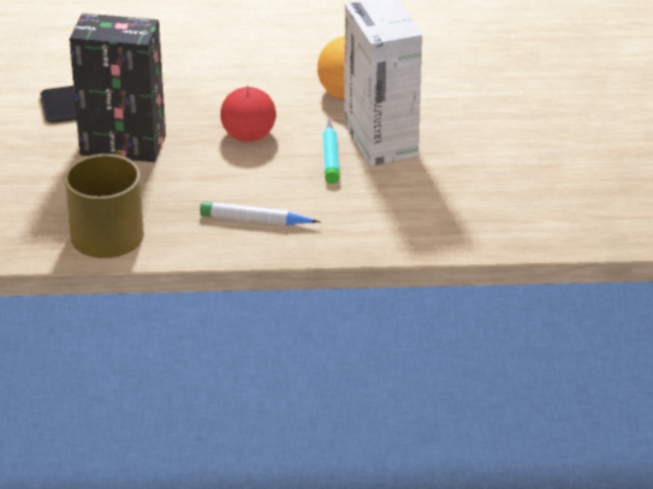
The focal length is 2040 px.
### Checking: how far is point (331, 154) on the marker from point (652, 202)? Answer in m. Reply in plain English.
0.37 m

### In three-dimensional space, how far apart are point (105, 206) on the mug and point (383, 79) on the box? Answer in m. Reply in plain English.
Just about 0.35 m.

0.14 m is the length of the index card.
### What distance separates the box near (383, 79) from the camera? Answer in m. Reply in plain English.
Somewhere near 2.31 m.

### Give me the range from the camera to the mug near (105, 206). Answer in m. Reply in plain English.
About 2.2 m.

